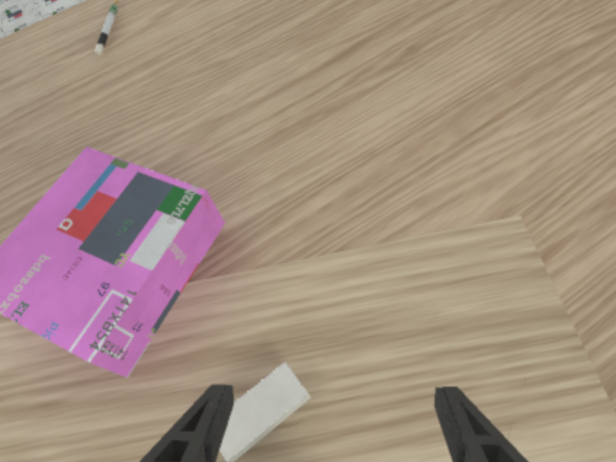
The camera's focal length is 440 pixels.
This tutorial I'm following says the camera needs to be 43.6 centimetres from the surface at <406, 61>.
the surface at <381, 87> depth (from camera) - 38 centimetres.
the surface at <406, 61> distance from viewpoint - 39.3 centimetres.
